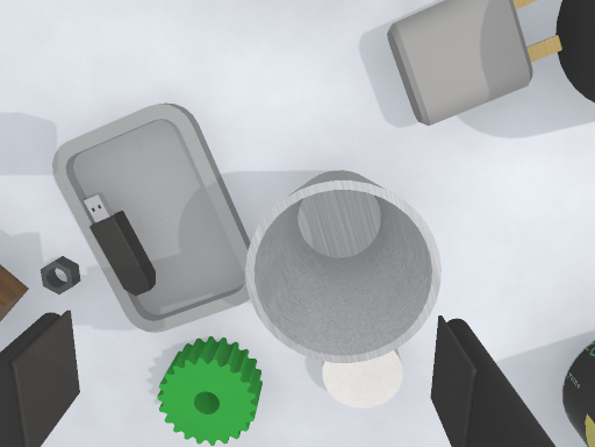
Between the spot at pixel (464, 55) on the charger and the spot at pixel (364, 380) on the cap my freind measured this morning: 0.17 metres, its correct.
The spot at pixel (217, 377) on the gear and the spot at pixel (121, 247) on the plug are 0.086 metres apart.
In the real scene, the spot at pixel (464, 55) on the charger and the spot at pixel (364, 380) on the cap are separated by 0.17 metres, point to point.
